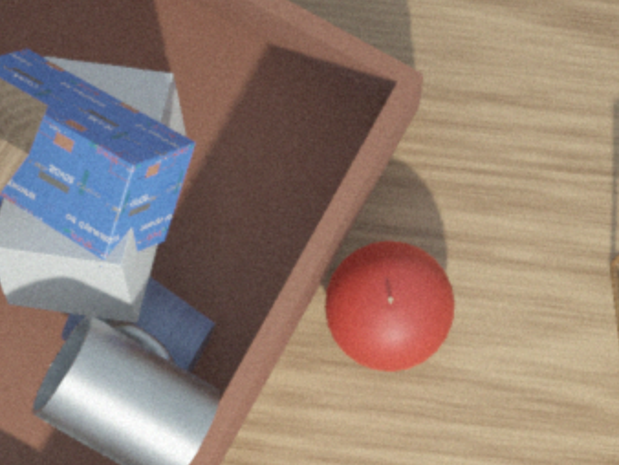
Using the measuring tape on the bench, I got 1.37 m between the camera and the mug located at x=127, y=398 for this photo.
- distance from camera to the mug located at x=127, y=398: 1.37 m
